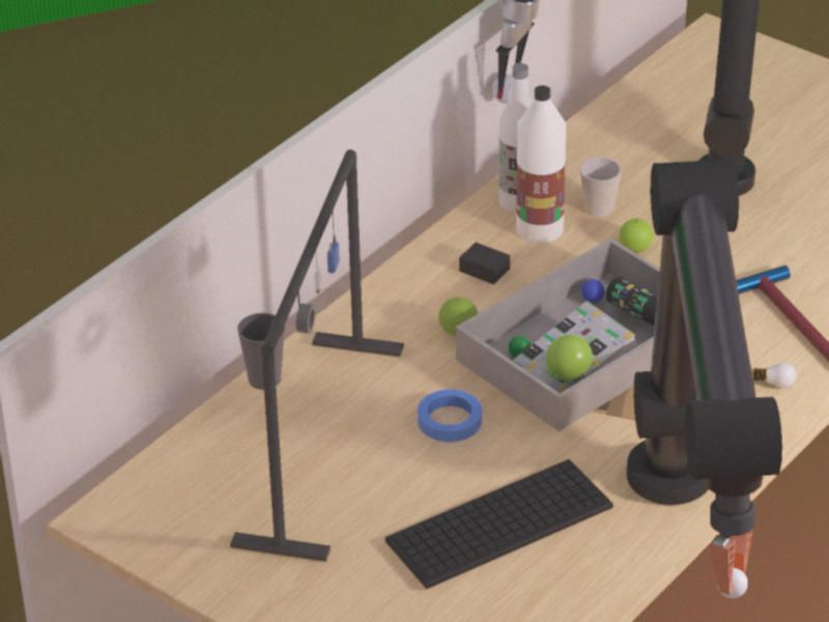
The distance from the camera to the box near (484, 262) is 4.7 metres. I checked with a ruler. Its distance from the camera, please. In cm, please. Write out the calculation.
Depth = 470.0 cm (from the question)
Answer: 470.0 cm
